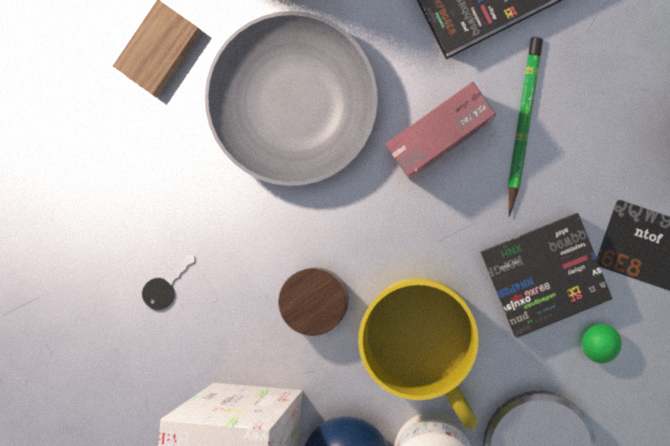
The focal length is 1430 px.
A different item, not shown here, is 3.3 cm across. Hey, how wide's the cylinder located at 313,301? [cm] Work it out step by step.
Depth ≈ 106.4 cm
Edges: (278, 301), (348, 301)
Span in pixels = 348 − 278 = 70 px
Real span = depth × span in pixels / focal length = 106.4 × 70 / 1430 = 5.2 cm
